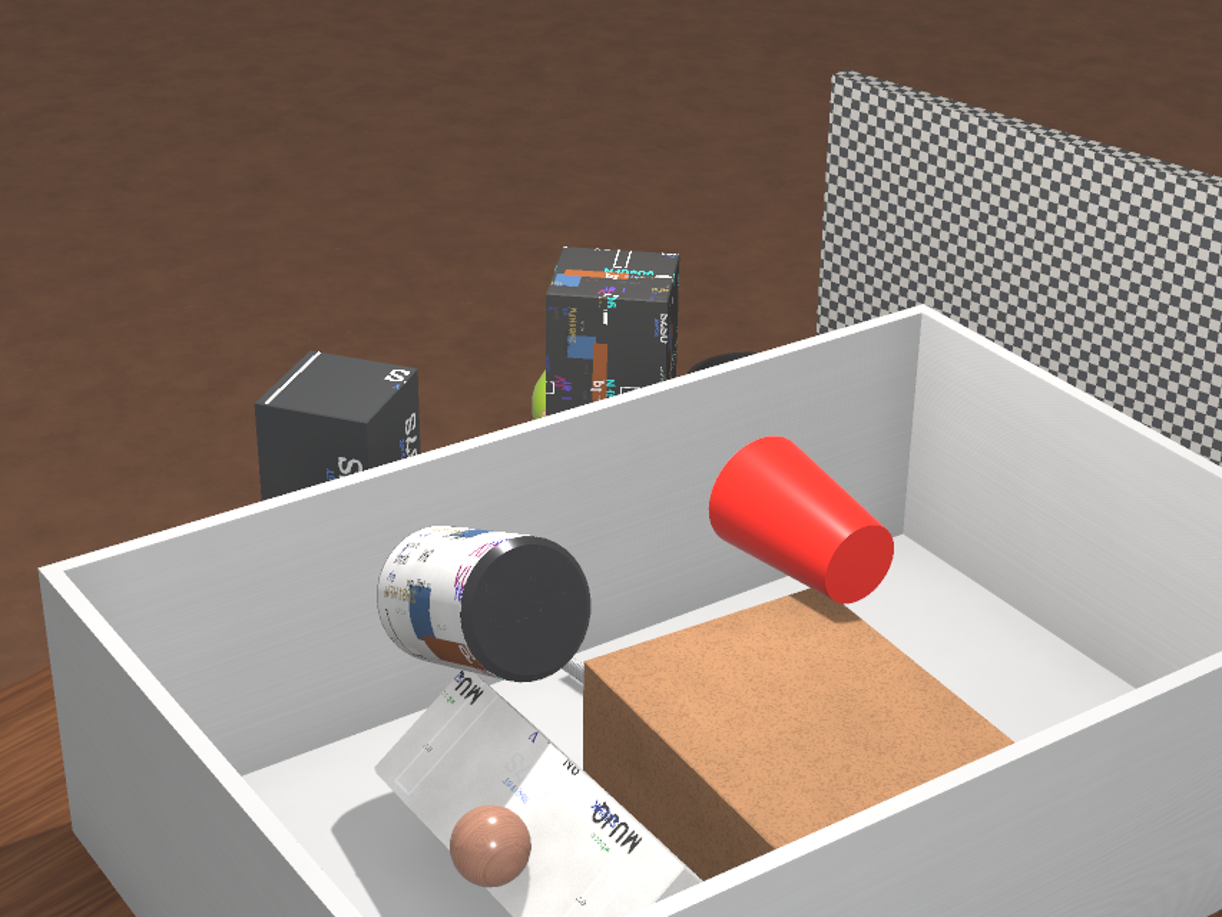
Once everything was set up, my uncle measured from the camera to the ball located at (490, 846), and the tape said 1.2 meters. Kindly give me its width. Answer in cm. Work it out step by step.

Distance ~ 120.0 cm (given)
Edge pixels: (450, 846), (530, 846)
Apparent size = 530 - 450 = 80 px
Focal length ~ 2240 px
True size = distance * apparent size / focal length = 120.0 * 80 / 2240 = 4.3 cm
